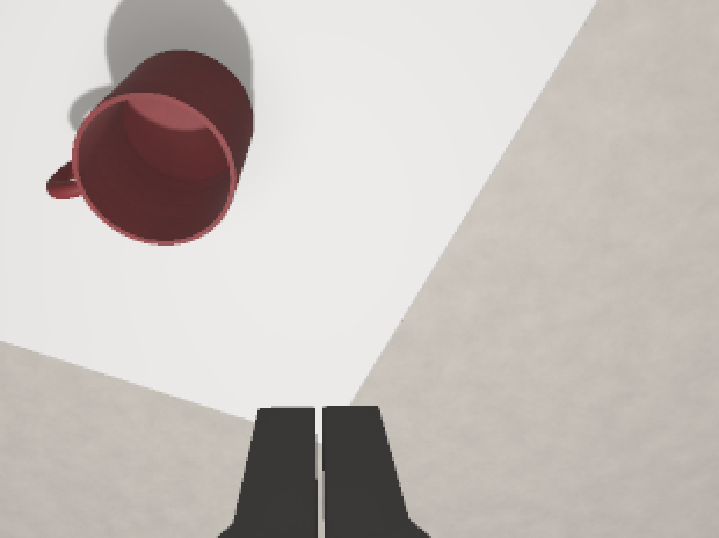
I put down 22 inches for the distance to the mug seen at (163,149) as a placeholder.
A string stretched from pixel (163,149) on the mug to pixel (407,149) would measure 7 inches.
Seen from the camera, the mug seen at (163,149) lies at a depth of 17 inches.
